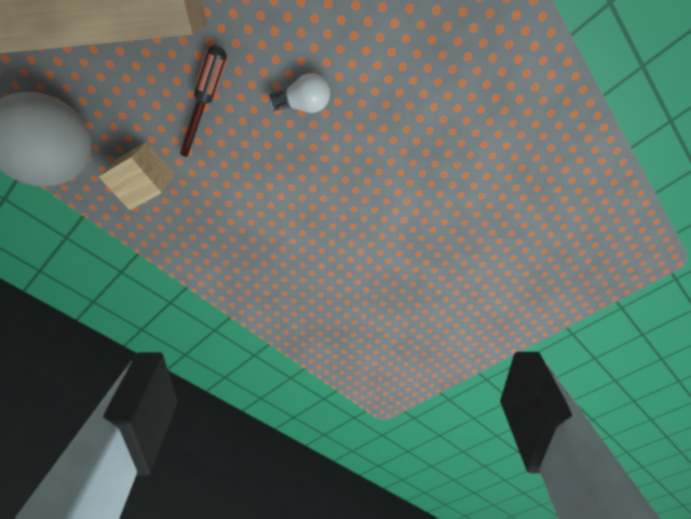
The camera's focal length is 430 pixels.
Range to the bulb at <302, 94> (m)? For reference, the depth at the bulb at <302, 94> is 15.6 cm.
It's 0.156 metres, as stated.
